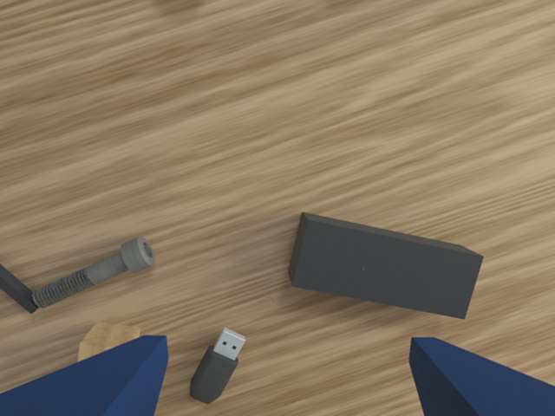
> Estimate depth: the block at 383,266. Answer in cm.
about 19.6cm
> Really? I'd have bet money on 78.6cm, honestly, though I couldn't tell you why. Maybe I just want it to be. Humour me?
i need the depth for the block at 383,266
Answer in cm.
about 19.6cm
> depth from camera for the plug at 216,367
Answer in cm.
about 21cm
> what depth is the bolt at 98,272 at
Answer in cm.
about 19.5cm
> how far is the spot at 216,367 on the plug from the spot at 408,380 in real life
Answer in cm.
about 10.4cm
